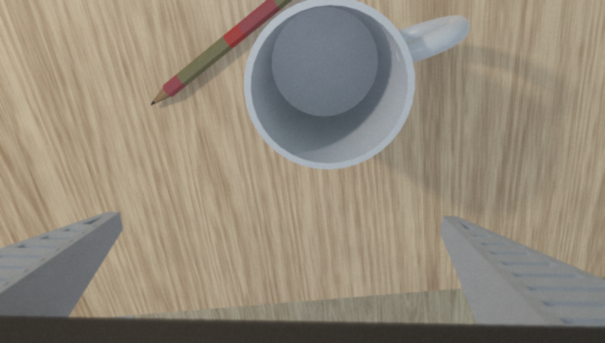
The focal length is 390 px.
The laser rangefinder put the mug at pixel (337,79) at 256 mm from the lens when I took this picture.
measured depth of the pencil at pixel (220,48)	246 mm
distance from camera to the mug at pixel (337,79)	256 mm
